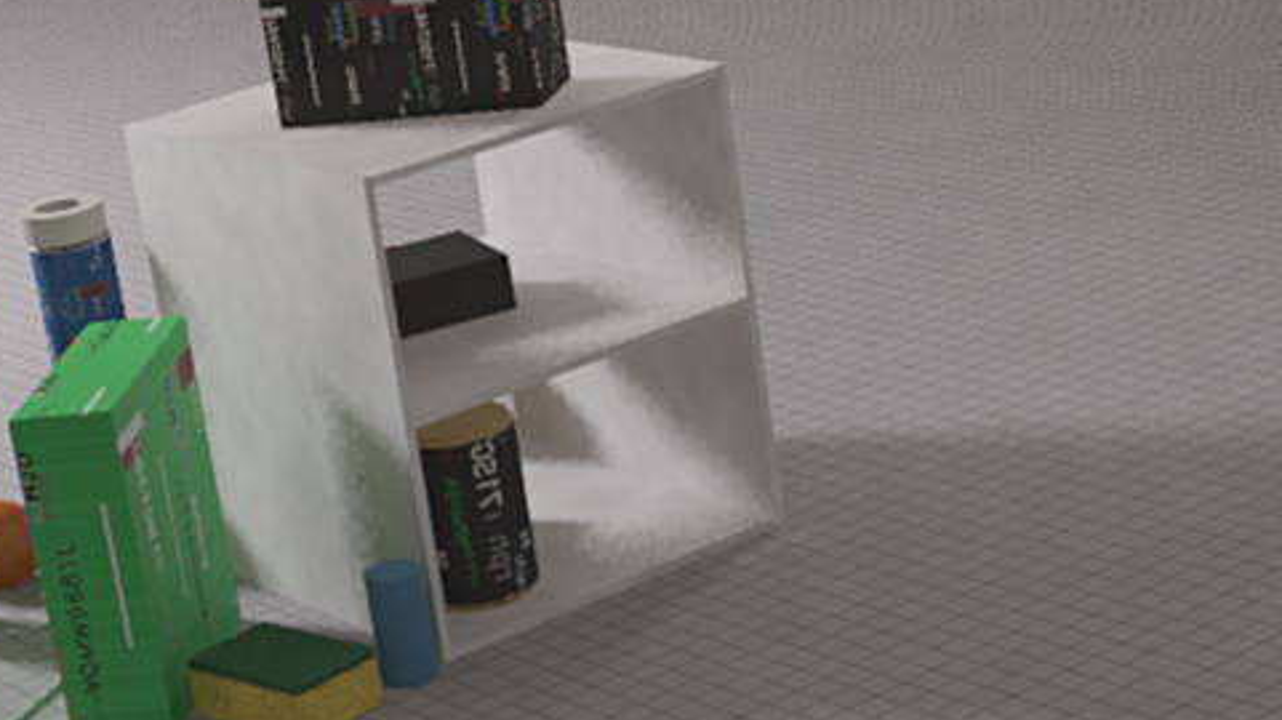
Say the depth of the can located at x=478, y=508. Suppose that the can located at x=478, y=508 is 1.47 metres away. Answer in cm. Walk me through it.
Distance from the camera ≈ 147.0 cm (given)
There's nothing to calculate: the depth is 147.0 cm.
